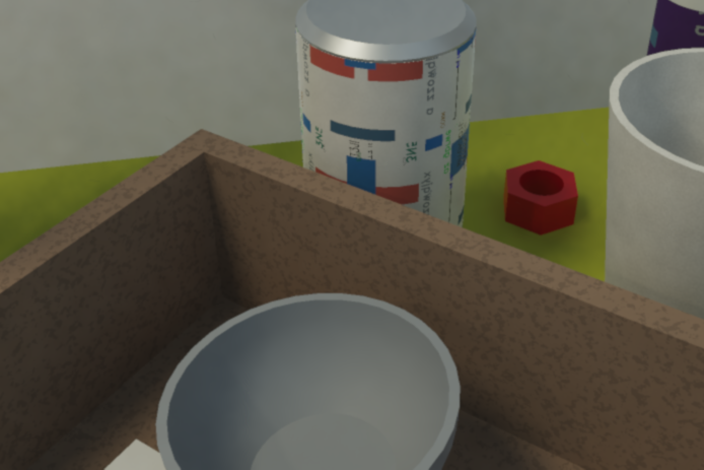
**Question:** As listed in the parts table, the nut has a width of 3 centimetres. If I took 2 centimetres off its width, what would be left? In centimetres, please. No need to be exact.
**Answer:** 1 centimetre

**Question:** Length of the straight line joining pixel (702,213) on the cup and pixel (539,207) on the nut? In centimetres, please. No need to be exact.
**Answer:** about 12 centimetres

